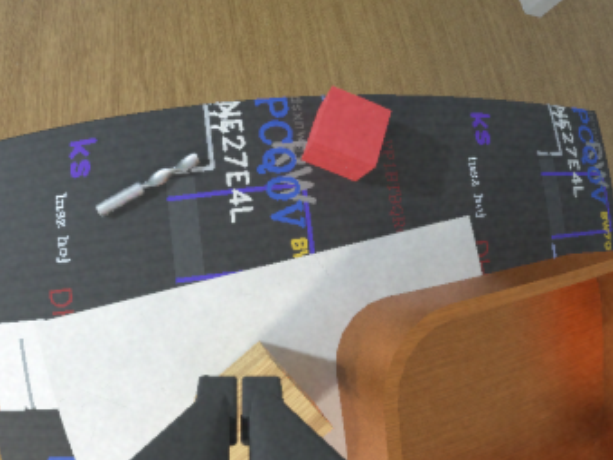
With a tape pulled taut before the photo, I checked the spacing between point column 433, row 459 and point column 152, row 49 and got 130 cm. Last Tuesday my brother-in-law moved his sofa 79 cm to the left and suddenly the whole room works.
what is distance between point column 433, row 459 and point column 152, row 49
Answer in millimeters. 1300 mm
